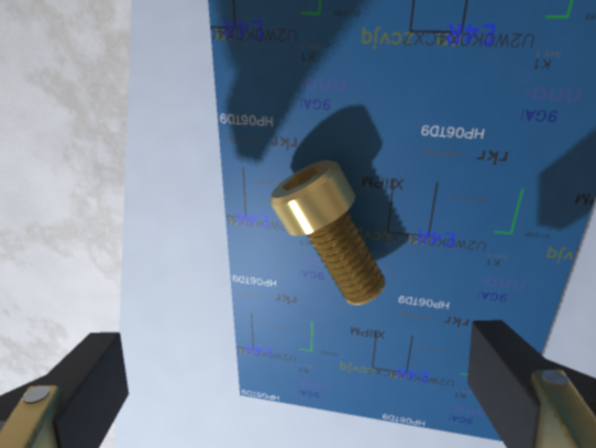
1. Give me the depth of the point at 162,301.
0.204 metres
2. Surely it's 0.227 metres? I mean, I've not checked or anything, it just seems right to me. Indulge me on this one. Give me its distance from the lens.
0.204 metres
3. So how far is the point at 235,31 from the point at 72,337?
0.191 metres
